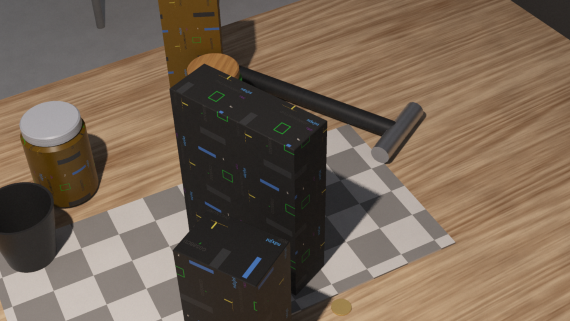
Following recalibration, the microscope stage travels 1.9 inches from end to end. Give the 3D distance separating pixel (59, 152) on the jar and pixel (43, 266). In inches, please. 5.4
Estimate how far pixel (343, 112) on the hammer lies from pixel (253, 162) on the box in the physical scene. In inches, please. 13.3
